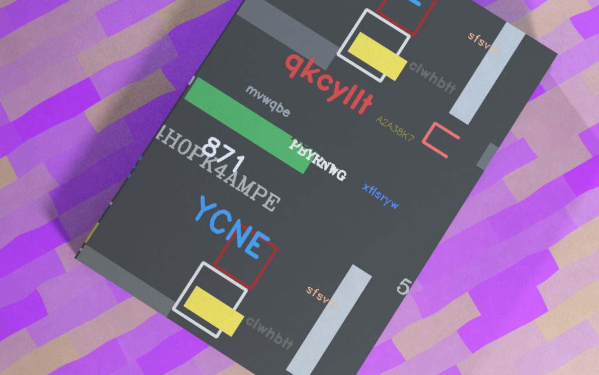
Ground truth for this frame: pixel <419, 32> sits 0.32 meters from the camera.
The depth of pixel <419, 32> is 0.32 meters.
